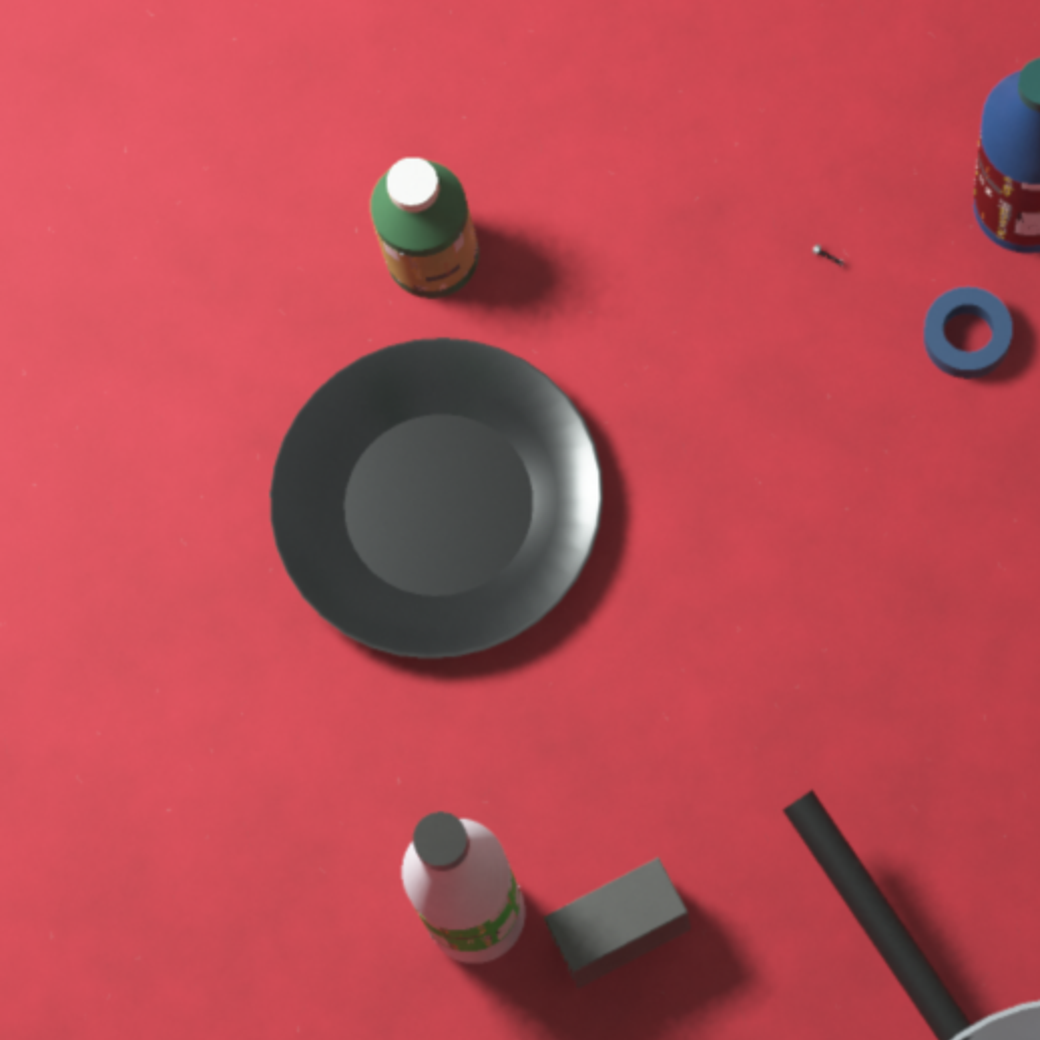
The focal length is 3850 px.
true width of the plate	20 cm
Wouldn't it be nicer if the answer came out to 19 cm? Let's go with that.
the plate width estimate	20 cm
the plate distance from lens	241 cm
